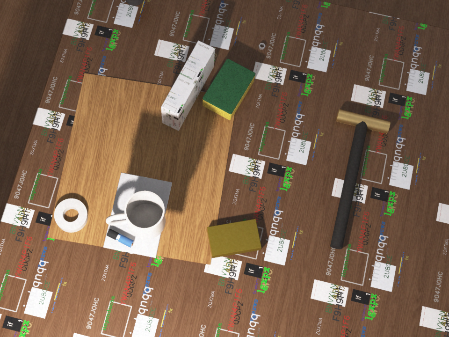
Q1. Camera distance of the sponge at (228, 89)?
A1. 1.7 metres

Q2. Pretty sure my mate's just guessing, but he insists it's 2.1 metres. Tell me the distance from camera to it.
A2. 1.7 metres

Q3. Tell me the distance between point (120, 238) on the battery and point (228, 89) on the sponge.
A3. 0.42 metres

